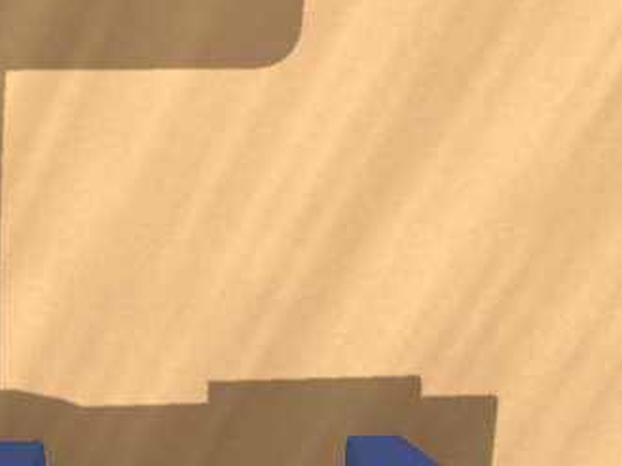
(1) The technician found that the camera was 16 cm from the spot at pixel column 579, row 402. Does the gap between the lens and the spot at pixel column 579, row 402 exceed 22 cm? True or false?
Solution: False
